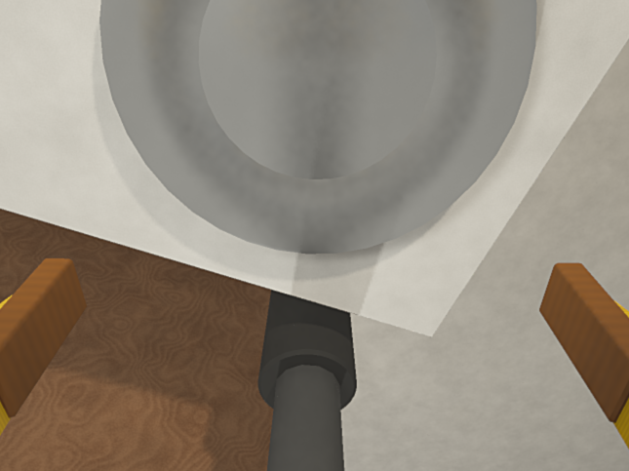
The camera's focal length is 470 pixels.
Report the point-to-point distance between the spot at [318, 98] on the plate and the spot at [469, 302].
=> Estimated: 103.2 cm.
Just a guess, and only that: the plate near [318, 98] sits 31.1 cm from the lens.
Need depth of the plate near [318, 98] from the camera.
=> 30.6 cm, roughly.
